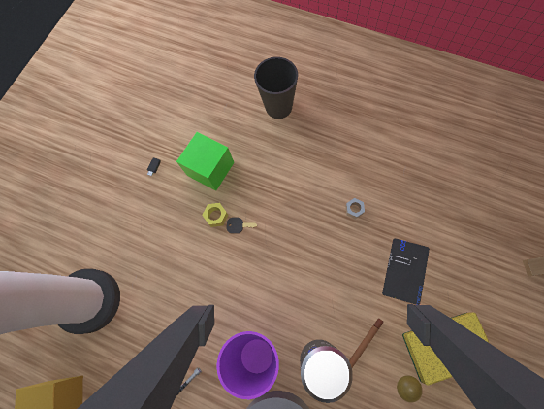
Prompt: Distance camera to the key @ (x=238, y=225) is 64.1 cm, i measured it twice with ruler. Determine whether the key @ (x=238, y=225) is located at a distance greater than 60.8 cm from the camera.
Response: Yes.

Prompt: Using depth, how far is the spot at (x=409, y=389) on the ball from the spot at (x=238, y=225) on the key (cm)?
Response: 36.6 cm.

